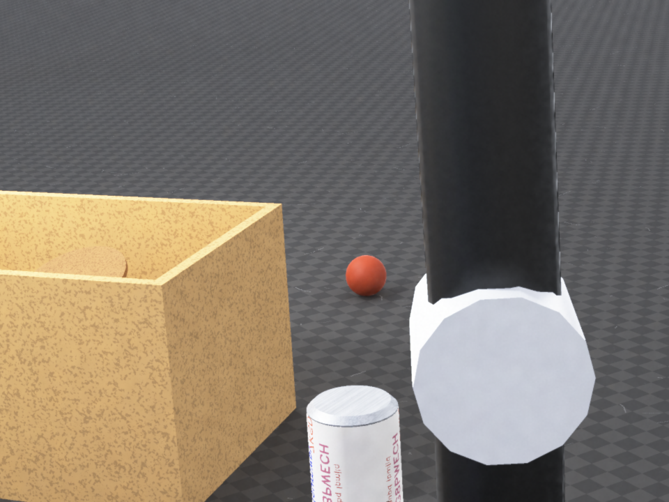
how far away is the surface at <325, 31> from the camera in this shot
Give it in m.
3.108 m
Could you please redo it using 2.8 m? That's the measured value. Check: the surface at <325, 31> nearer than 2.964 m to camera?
Yep
